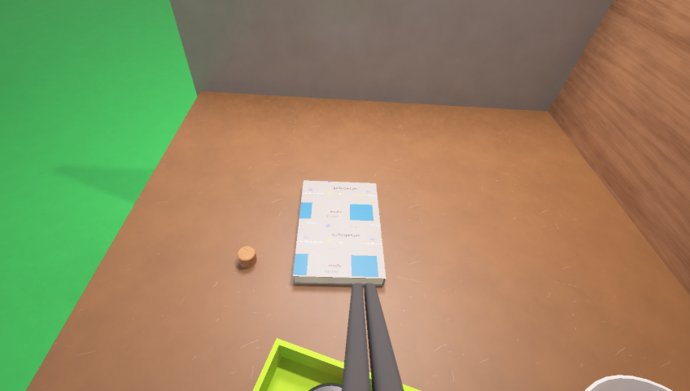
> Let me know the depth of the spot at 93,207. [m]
1.4 meters.
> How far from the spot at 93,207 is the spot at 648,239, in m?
1.804 meters.
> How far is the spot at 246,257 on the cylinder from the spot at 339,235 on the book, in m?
0.146 meters.
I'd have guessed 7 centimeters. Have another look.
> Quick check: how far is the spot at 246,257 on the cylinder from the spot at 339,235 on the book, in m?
0.146 meters.
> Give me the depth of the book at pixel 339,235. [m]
0.529 meters.
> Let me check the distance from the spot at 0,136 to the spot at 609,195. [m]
2.507 meters.
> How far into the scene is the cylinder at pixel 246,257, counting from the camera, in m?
0.491 meters.
